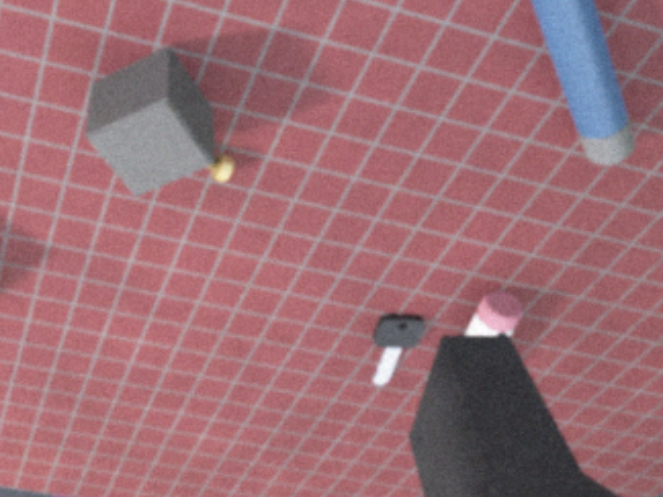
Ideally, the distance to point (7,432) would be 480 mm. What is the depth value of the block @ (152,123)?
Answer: 263 mm
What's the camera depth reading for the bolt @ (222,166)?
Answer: 308 mm
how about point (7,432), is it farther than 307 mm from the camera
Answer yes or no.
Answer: Yes
